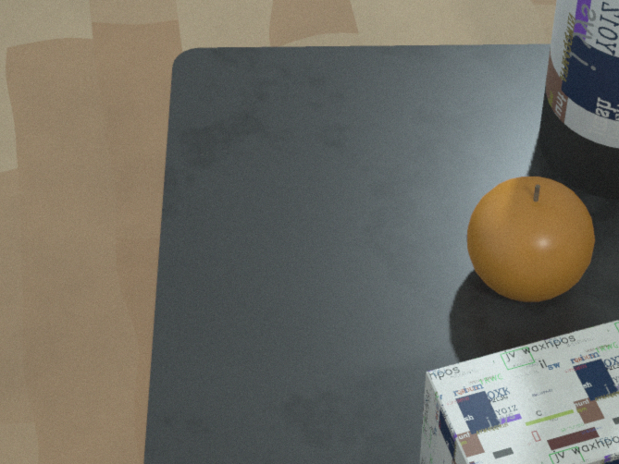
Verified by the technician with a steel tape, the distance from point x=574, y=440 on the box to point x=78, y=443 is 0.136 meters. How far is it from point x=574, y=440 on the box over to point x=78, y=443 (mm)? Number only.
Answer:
136
